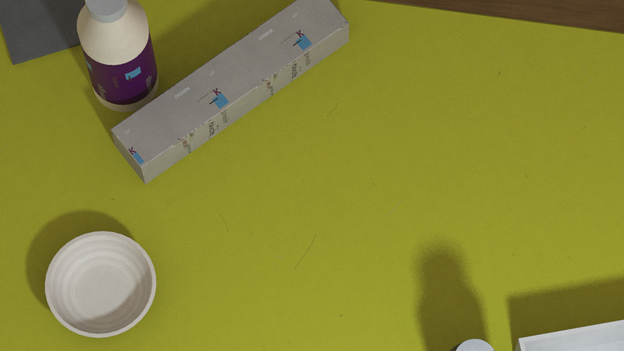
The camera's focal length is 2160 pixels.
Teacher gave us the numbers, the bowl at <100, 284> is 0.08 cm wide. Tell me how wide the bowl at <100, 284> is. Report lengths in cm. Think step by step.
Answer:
0.08 cm can't be right, so I'll go by the picture.
Depth: about 162.6 cm
Opposite edges: (61, 323), (139, 245)
Size in pixels = sqrt((139 - 61)^2 + (323 - 245)^2) = 110 px
True size = depth * size in pixels / focal length = 162.6 * 110 / 2160 = 8.3 cm
